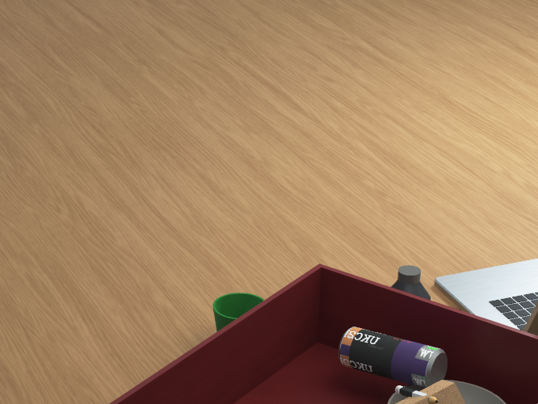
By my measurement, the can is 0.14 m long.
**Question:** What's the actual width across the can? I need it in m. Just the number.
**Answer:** 0.05

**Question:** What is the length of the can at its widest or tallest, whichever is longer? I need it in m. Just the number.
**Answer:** 0.14

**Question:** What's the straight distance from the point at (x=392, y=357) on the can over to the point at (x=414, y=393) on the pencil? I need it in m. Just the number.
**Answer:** 0.12

